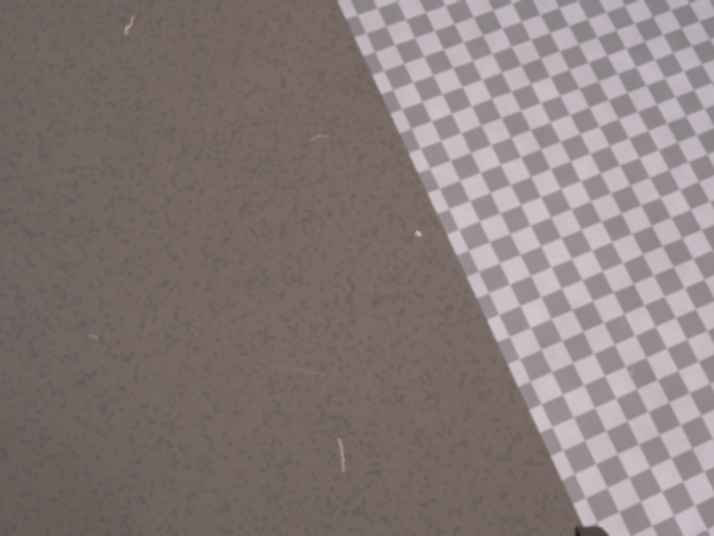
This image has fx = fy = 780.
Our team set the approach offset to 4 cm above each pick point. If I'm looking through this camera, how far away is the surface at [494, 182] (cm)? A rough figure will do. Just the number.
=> 105
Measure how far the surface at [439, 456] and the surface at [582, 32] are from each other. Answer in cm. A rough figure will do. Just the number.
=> 103
